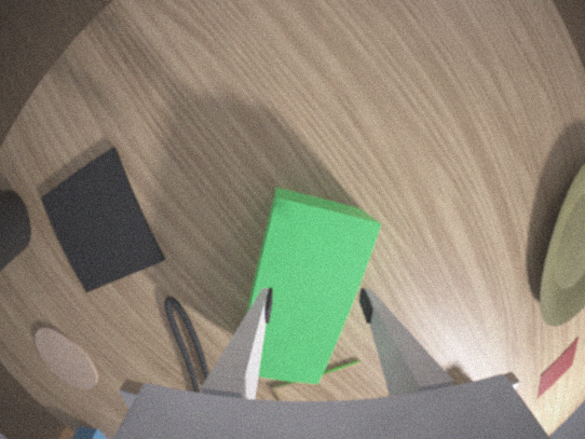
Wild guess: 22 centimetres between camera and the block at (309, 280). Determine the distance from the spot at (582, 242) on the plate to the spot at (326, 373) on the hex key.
About 36 centimetres, straight-line.
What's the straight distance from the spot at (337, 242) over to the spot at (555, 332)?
About 41 centimetres, straight-line.
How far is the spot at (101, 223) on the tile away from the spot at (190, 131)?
Estimated: 10 centimetres.
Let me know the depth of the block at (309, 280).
It's 16 centimetres away.
